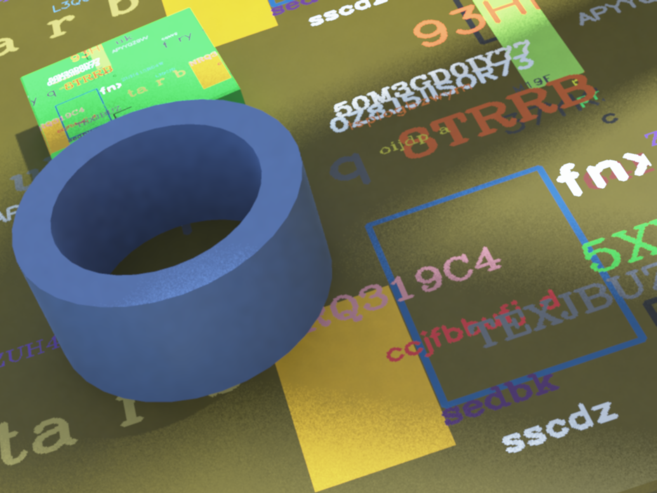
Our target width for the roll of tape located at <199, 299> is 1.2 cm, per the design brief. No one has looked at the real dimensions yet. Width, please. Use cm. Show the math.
Distance ~ 47.0 cm
Endpoints: (34, 294), (316, 209)
Size in the image = sqrt((316 - 34)**2 + (294 - 209)**2) = 295 px
Focal length ~ 1390 px
Actual size = distance * size in the image / focal length = 47.0 * 295 / 1390 = 10.0 cm
